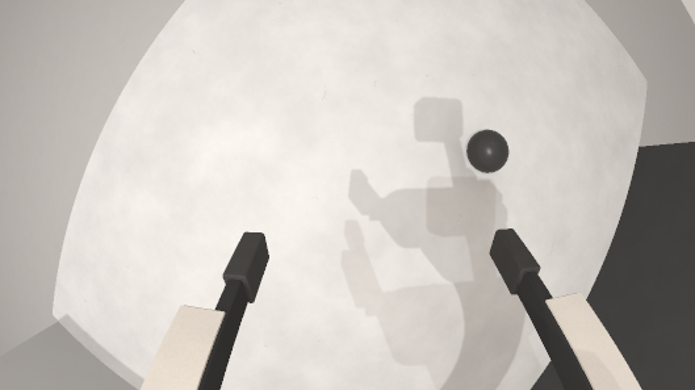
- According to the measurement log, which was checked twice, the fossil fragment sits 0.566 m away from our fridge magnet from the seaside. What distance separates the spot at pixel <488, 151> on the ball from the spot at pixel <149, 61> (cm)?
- Close to 35.8 cm.
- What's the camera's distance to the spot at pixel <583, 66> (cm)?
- Looks like 29.6 cm.
